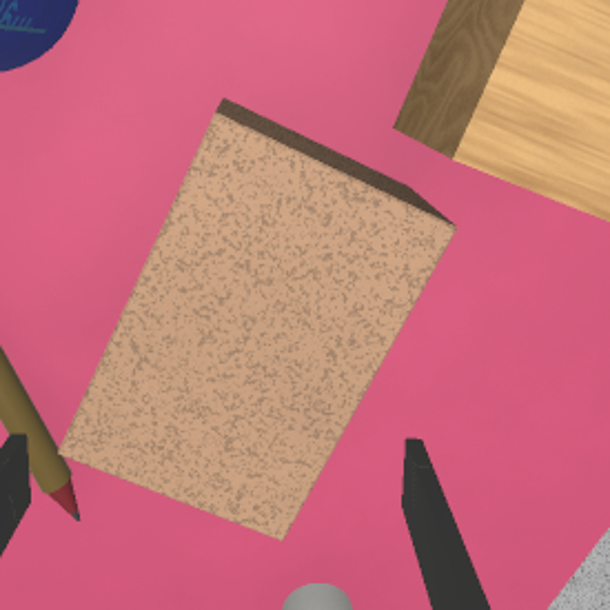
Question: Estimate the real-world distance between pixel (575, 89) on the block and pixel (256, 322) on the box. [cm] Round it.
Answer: Around 10 centimetres

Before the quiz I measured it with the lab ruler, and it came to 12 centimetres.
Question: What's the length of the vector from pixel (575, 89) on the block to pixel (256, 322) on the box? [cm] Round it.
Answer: 12 centimetres

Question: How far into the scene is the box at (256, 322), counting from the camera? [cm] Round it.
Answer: Around 21 centimetres

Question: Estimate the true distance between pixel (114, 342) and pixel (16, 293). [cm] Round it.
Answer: Around 9 centimetres

